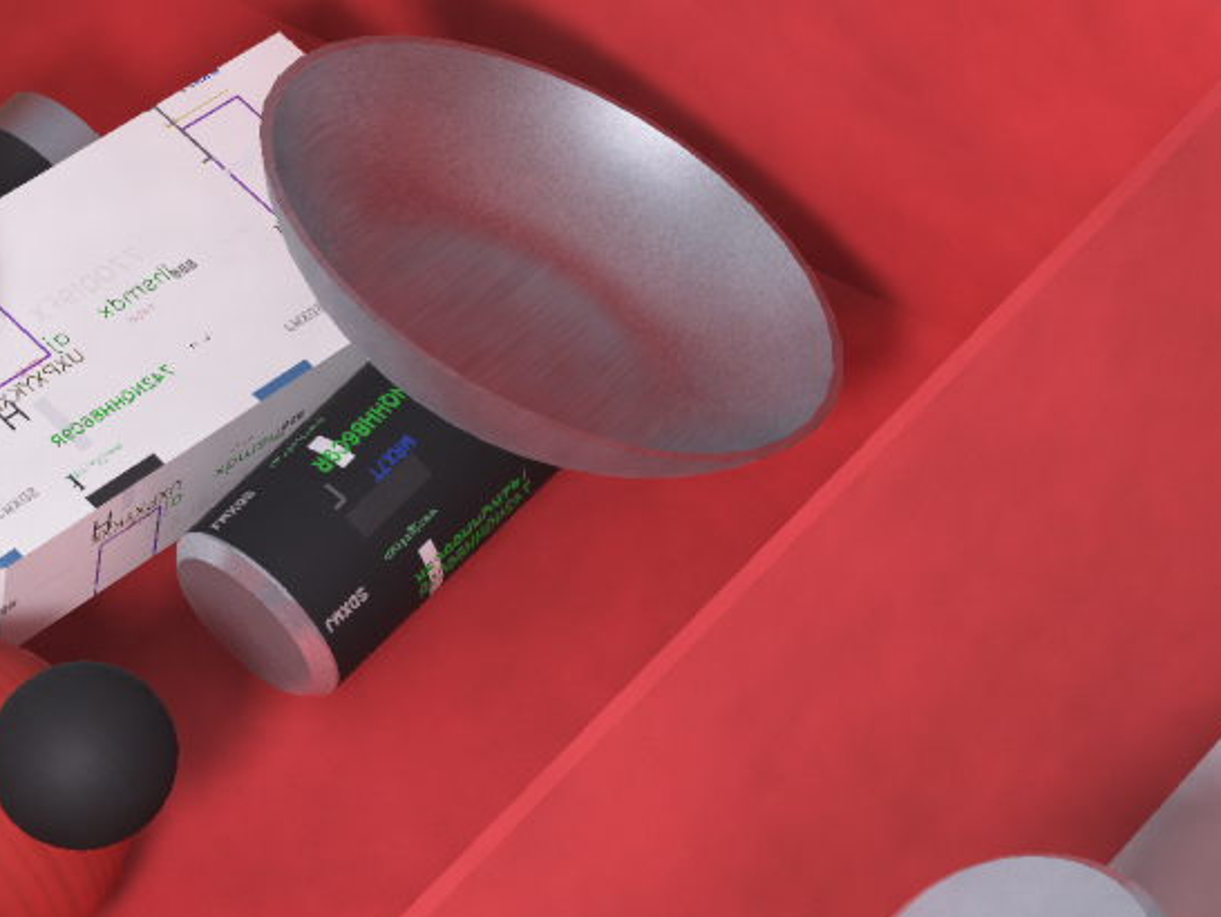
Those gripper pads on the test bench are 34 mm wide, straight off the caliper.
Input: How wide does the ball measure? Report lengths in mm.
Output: 42 mm
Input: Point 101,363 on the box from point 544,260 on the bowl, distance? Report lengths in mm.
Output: 112 mm
